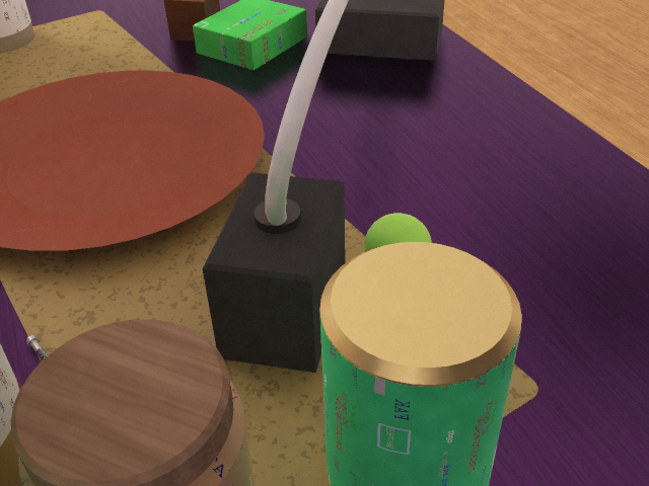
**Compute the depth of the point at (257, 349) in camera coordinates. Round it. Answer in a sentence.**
I'd estimate 38 cm.

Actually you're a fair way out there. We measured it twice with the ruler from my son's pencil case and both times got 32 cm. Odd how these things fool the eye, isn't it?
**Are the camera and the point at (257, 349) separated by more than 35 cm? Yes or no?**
No

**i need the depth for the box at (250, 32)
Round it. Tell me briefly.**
55 cm from the camera.

